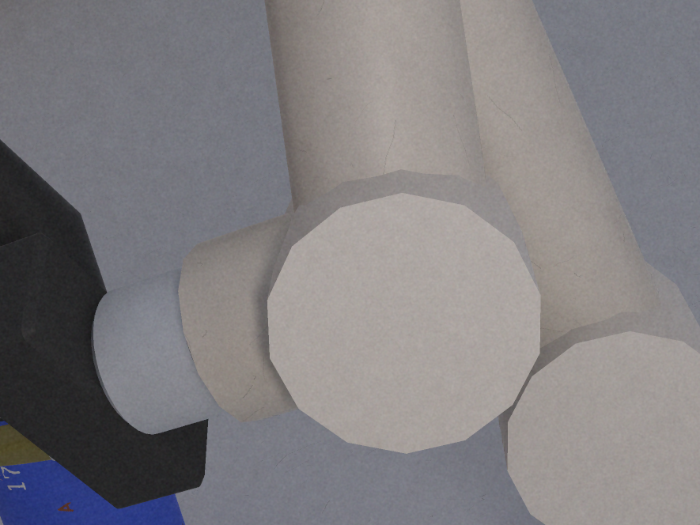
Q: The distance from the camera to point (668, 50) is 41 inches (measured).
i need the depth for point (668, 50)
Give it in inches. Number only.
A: 41
